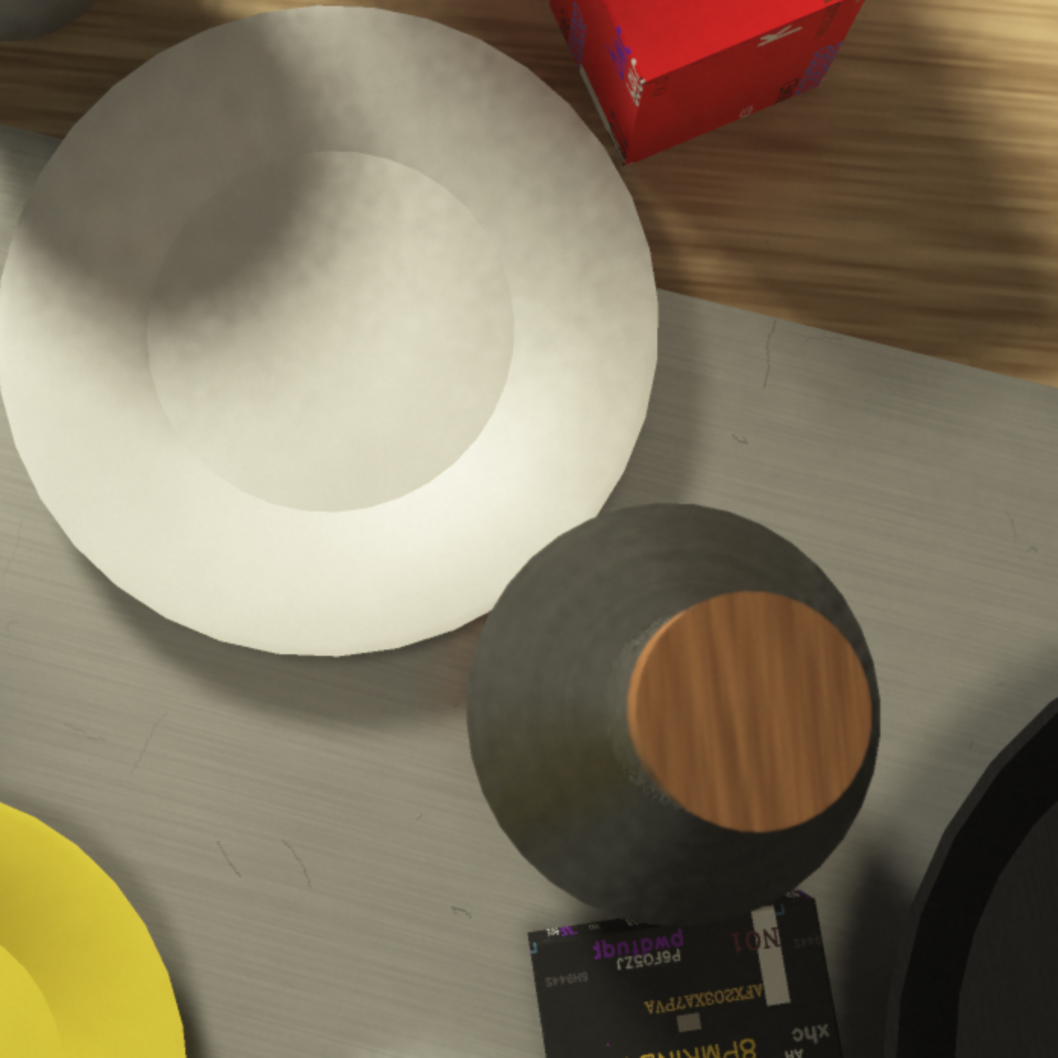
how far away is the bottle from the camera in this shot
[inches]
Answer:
10.1
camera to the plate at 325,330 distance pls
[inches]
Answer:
22.4
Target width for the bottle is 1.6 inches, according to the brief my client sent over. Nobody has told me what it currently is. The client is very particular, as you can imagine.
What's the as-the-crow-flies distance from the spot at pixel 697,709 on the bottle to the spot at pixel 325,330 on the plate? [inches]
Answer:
12.7
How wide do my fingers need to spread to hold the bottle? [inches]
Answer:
2.9
